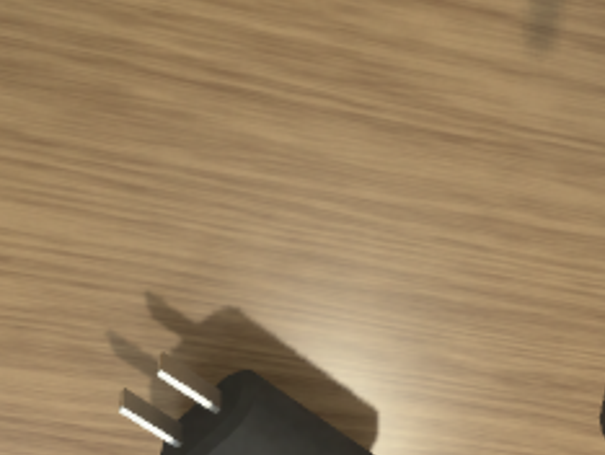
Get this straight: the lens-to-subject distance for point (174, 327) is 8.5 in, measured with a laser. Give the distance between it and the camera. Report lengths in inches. 8.5 in.
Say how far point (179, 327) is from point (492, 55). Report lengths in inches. About 3.7 in.
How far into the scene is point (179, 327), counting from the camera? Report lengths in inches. About 8.5 in.
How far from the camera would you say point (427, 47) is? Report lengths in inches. About 7.4 in.
